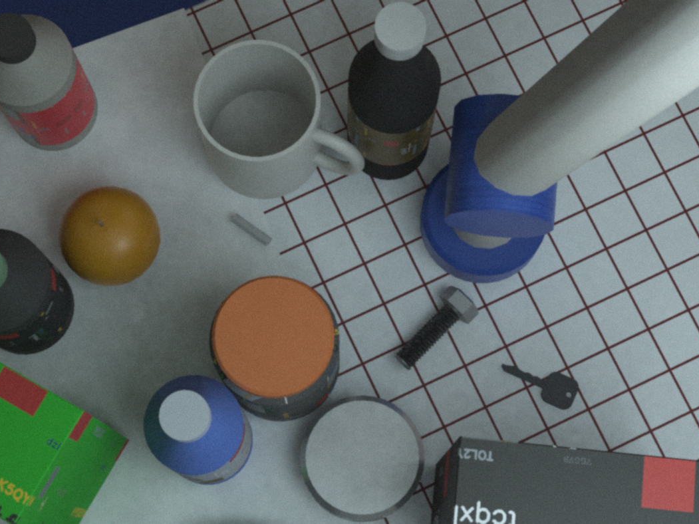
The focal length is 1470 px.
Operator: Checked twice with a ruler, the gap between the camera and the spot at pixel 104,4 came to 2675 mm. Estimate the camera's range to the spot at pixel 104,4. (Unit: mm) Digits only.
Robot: 2675
